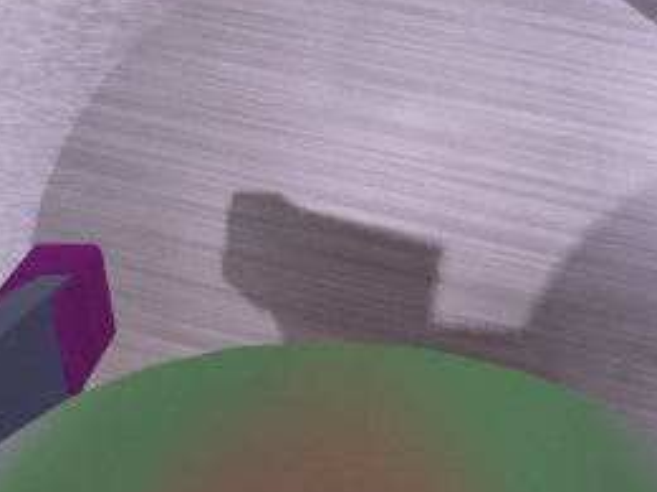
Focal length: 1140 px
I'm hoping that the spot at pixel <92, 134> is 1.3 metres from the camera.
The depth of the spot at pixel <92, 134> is 0.188 metres.
